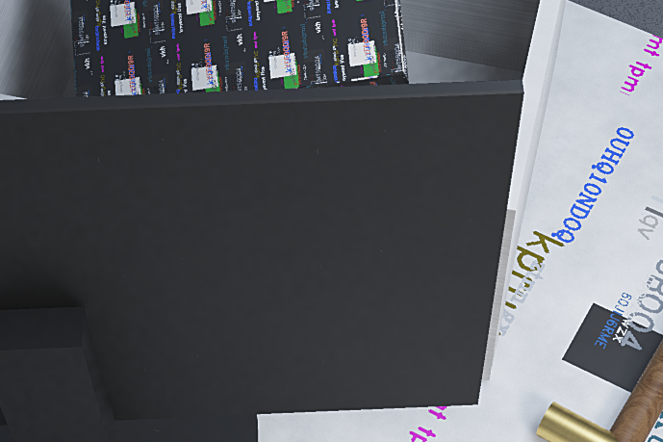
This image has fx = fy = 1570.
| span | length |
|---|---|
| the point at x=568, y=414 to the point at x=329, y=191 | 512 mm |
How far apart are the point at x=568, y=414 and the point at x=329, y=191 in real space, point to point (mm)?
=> 512 mm
